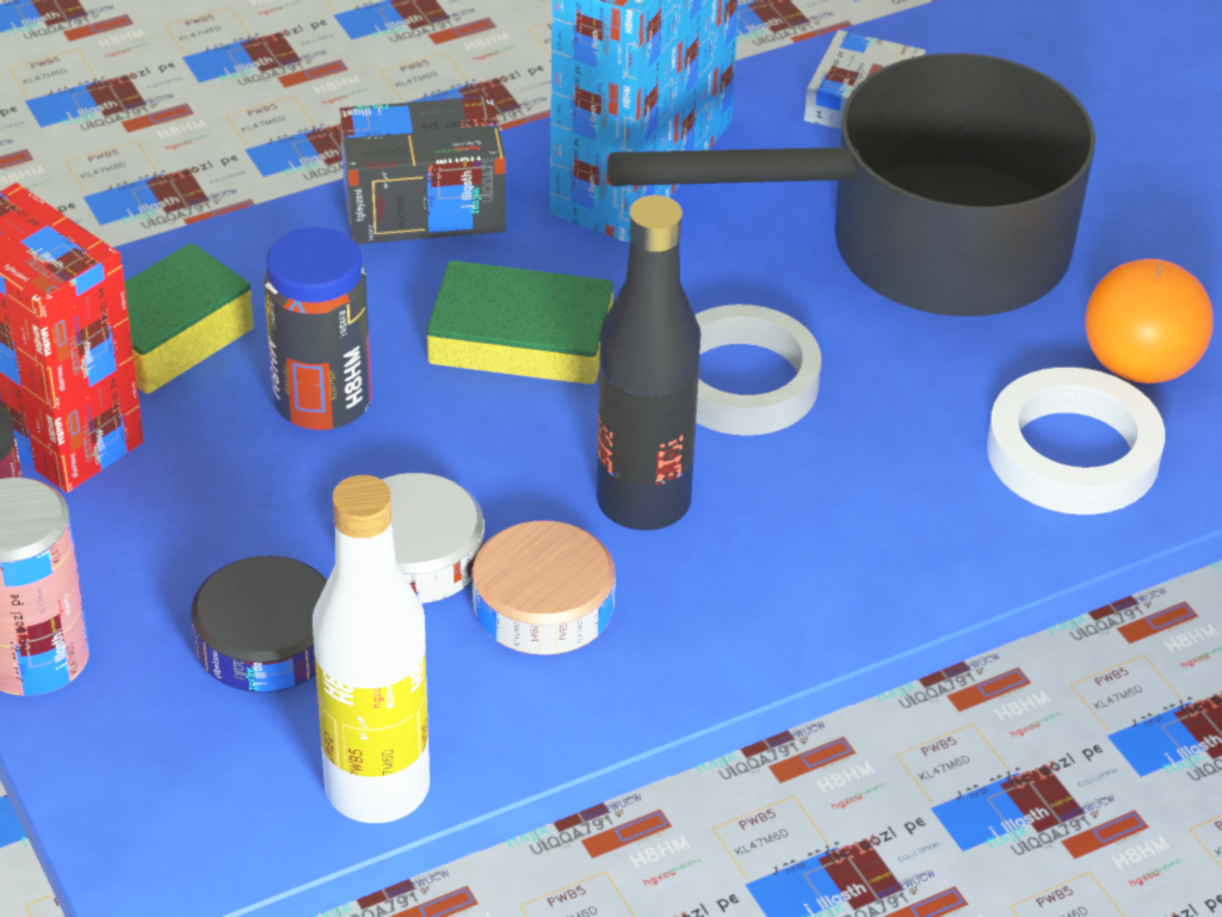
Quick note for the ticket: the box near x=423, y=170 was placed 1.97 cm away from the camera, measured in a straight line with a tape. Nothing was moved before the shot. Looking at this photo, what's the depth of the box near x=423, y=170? I think there's been a mix-up: it looks like 1.97 meters, not 1.97 cm.
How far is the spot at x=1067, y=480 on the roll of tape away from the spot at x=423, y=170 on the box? around 0.48 meters
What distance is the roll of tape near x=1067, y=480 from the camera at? around 1.83 meters
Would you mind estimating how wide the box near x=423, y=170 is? around 0.11 meters
